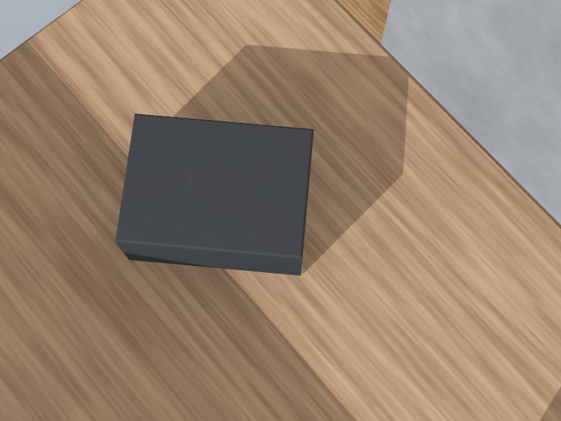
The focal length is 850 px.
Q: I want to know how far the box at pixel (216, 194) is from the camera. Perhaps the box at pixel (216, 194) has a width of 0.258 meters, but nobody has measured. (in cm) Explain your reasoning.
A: True size ≈ 6.4 cm
Endpoints: (123, 185), (307, 202)
Apparent size = √((307 - 123)² + (202 - 185)²) = 185 px
Depth = focal length × true size / apparent size = 850 × 6.4 / 185 = 29.4 cm
